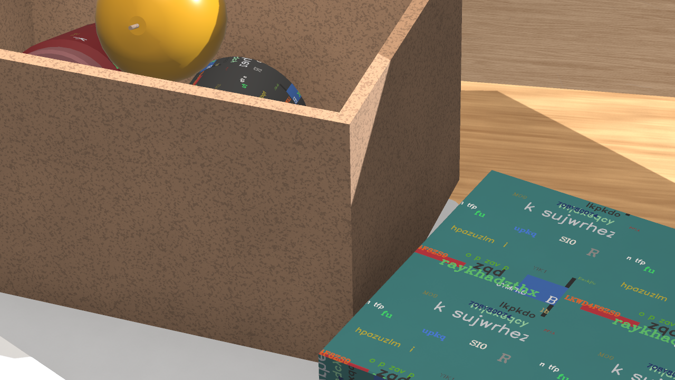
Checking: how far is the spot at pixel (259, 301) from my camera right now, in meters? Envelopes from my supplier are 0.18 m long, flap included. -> 1.33 m
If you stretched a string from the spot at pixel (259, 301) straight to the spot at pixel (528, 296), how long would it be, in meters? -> 0.15 m
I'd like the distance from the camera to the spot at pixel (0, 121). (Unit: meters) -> 1.32 m
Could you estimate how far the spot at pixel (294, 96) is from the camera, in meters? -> 1.44 m
